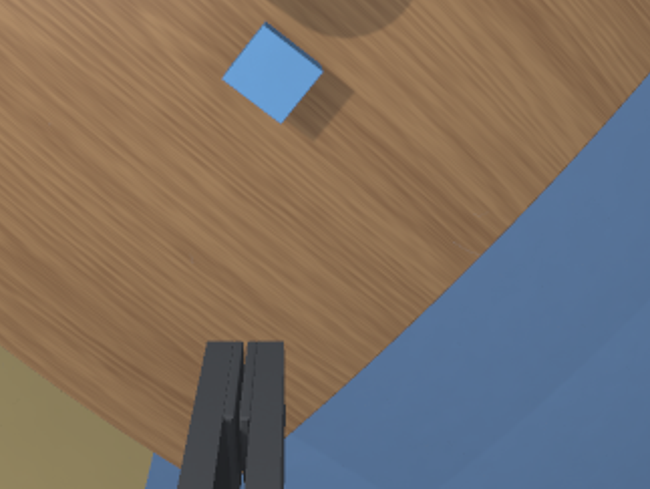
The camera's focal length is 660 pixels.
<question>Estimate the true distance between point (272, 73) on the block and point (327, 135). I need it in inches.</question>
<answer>2.5</answer>
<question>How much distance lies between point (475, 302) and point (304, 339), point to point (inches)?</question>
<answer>37.1</answer>
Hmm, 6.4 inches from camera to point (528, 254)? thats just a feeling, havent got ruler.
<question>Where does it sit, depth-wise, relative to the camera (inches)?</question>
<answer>51</answer>
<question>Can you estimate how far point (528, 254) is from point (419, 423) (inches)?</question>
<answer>18.1</answer>
